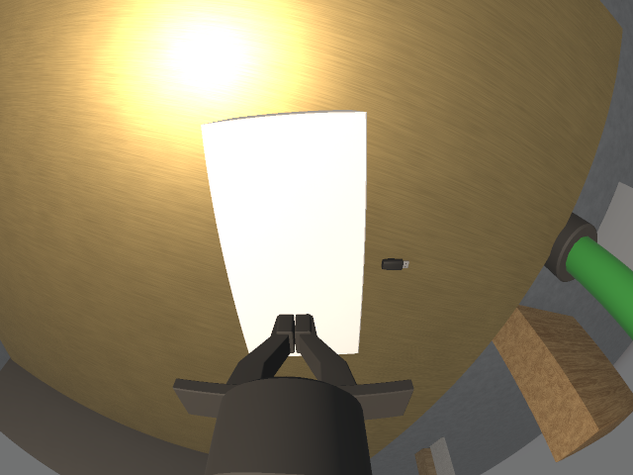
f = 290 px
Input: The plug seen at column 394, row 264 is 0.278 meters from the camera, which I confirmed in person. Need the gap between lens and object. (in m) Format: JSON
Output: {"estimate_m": 0.278}
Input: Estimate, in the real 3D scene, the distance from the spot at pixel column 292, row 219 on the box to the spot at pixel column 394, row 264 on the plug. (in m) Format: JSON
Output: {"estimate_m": 0.141}
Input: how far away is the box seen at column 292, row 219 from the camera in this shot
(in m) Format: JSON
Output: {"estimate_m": 0.18}
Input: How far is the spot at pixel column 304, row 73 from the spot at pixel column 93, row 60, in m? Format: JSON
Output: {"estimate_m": 0.217}
